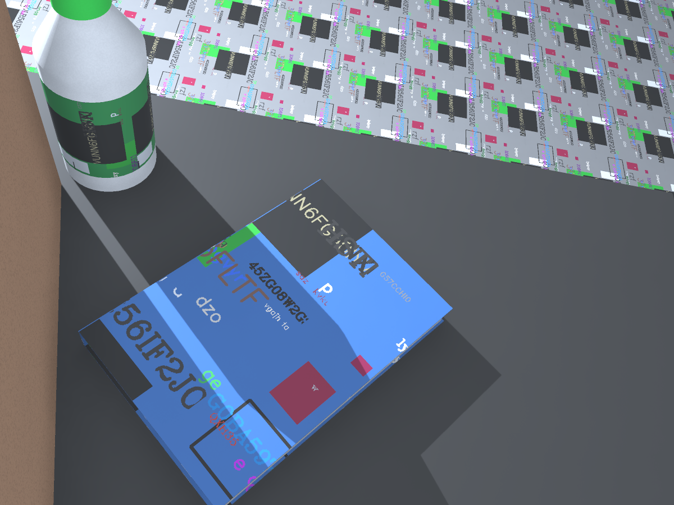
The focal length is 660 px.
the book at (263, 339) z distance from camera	38 cm
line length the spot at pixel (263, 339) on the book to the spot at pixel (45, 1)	147 cm
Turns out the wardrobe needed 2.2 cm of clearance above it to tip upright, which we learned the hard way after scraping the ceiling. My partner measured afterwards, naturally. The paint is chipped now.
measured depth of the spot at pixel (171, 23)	157 cm
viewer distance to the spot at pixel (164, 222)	43 cm
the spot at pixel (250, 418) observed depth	35 cm
